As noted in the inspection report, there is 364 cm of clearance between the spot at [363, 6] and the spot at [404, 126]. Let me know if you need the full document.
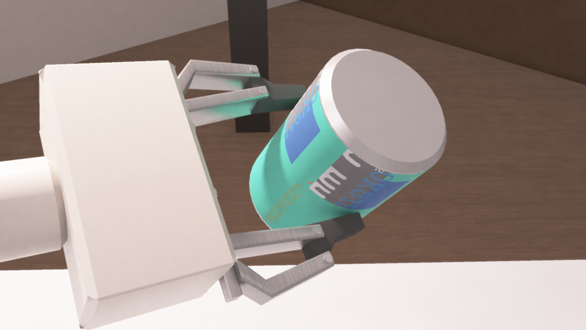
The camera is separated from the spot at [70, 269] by 25 cm.
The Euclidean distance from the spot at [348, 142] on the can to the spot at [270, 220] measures 11 cm.
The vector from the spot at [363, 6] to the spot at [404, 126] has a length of 364 cm.
